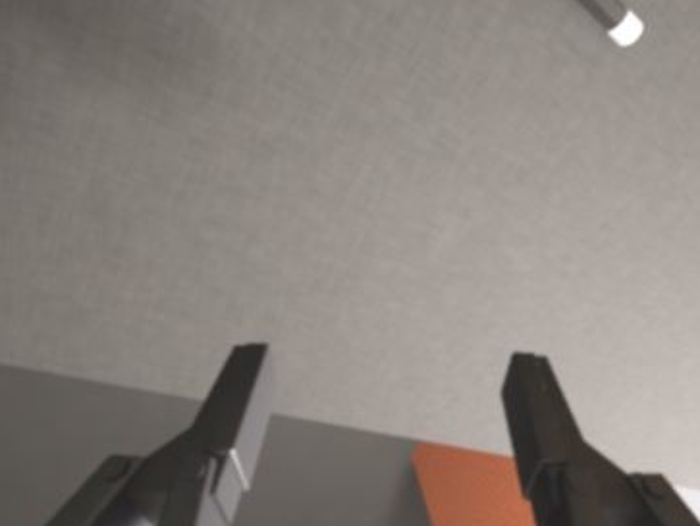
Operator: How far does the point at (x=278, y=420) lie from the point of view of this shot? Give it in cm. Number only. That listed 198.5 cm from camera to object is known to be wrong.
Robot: 149.3
